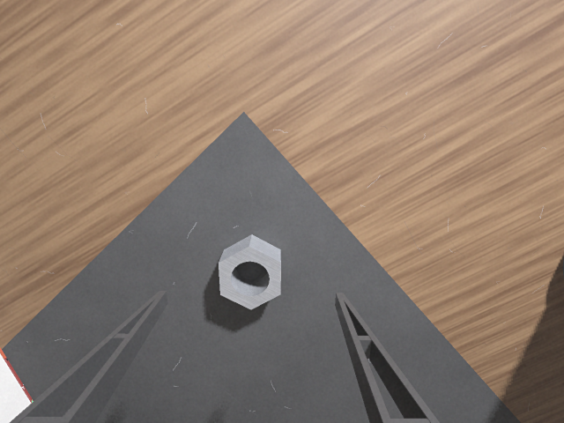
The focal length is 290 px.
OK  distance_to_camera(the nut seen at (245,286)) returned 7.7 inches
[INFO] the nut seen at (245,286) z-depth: 7.7 inches
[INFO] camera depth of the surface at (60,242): 7.7 inches
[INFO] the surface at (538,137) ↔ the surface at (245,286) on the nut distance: 8.2 inches
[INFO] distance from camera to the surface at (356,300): 8.4 inches
